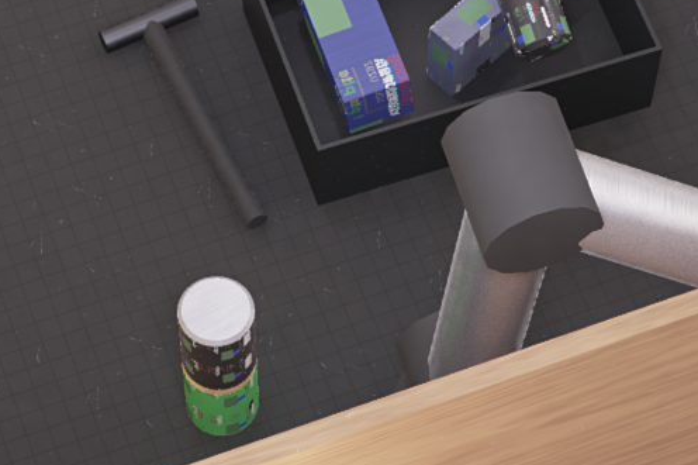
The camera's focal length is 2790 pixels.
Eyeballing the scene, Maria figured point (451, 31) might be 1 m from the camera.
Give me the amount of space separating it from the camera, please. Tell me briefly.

Depth: 2.96 m.

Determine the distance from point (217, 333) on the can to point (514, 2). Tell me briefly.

About 0.52 m.

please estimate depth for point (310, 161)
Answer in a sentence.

I'd estimate 2.94 m.

